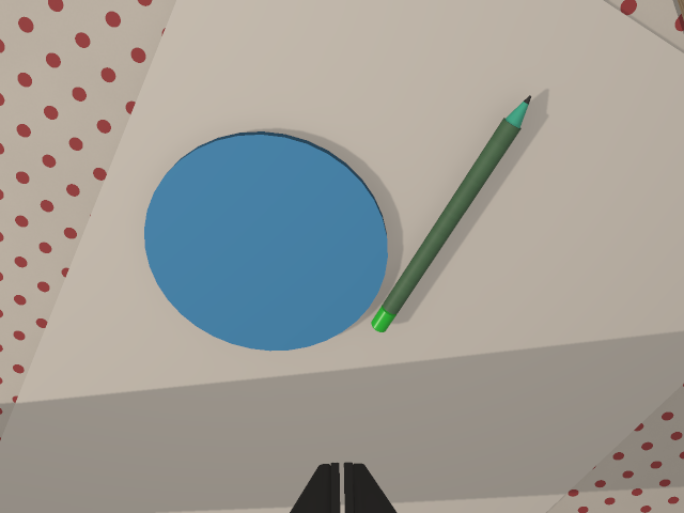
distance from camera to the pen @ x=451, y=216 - 26cm.
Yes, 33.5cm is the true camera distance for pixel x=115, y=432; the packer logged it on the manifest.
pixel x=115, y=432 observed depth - 33.5cm.
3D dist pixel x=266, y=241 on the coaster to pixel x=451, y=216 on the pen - 7.8cm.
